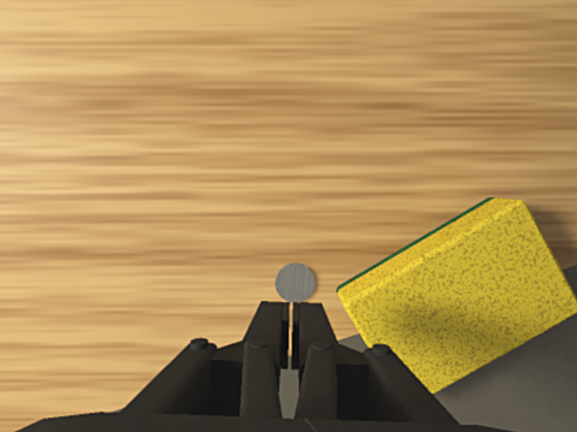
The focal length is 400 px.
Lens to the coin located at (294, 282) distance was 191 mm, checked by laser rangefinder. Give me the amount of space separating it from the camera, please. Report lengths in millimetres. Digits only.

191

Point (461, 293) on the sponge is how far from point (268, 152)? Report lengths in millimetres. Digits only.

104

